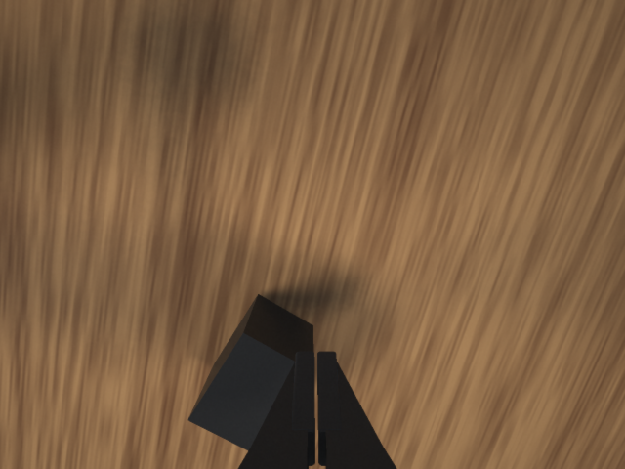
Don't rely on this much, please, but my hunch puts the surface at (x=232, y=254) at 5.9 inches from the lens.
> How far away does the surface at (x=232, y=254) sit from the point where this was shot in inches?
7 inches
